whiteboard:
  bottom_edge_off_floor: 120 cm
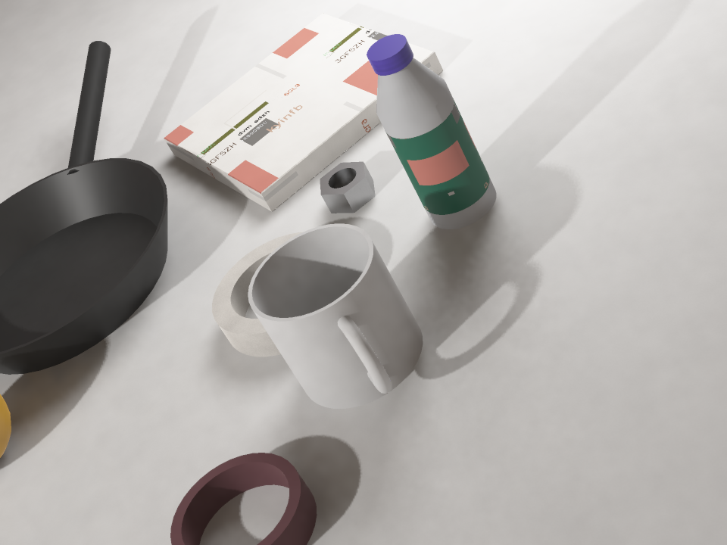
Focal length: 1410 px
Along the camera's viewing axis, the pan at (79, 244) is 124.6 cm out.
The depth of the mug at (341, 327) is 89.3 cm.
